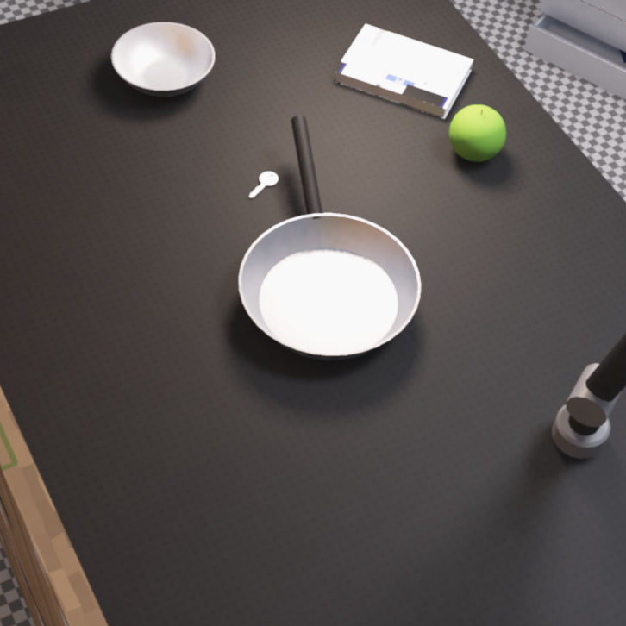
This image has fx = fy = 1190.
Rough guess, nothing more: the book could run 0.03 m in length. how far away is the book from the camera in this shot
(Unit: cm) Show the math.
Real size ≈ 18.9 cm
Edge pixels: (347, 51), (459, 89)
Apparent size = √((459 − 347)² + (89 − 51)²) = 118 px
Distance from the camera = focal length × real size / apparent size = 1190 × 18.9 / 118 = 190.6 cm
